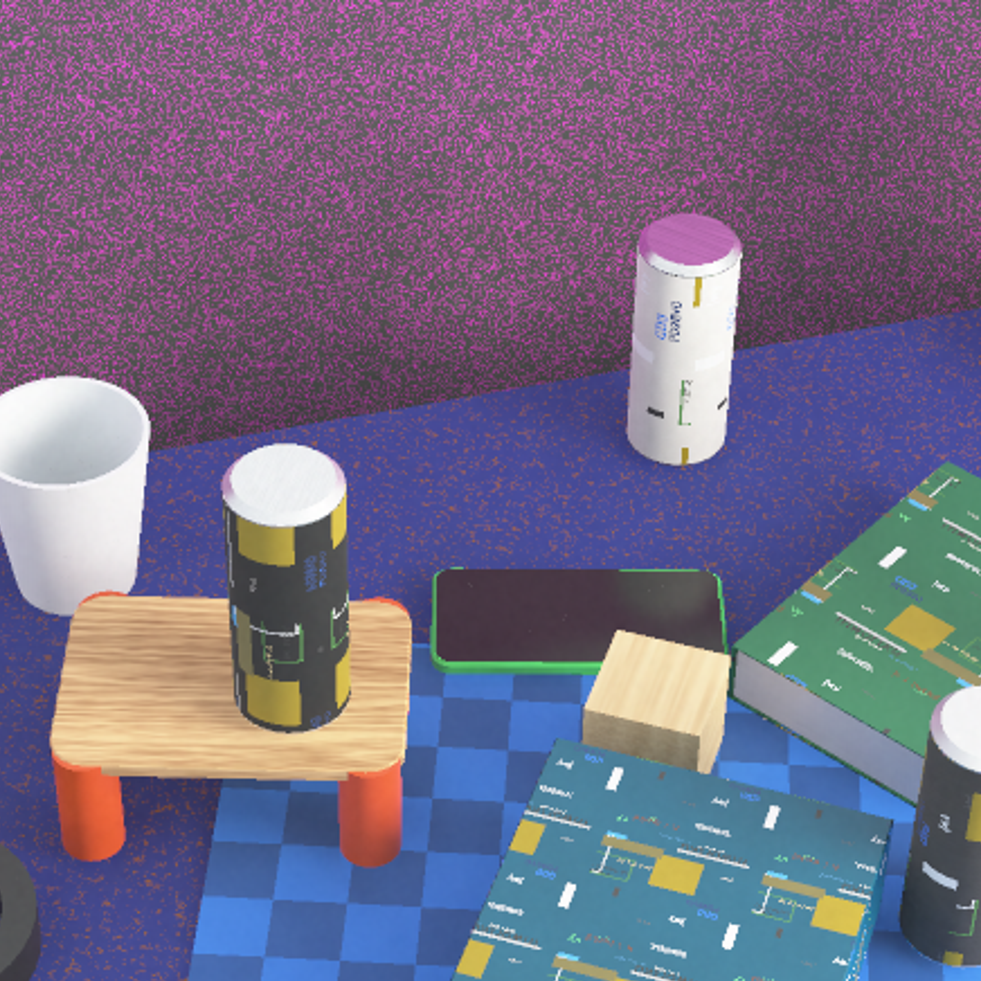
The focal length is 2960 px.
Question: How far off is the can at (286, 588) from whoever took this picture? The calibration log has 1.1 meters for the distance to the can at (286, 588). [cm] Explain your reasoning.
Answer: Distance ≈ 110.0 cm (from the question)
There's nothing to calculate: the depth is 110.0 cm.
